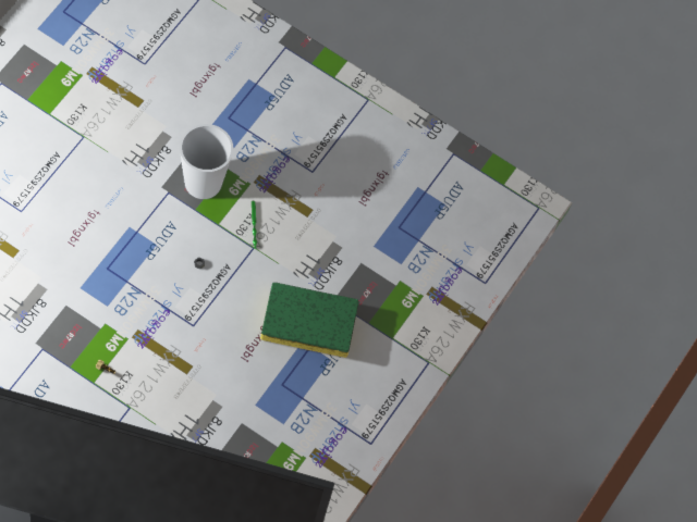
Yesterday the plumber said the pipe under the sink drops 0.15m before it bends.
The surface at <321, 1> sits 3.9m from the camera.
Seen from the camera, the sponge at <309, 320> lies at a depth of 2.7m.
